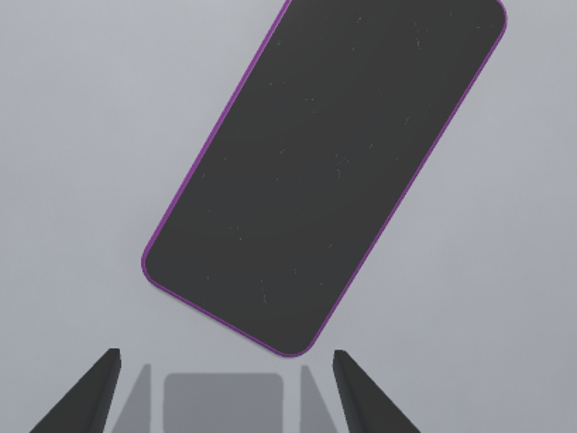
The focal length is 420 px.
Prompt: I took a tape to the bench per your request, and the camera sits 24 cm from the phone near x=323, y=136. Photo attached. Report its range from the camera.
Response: 24 cm

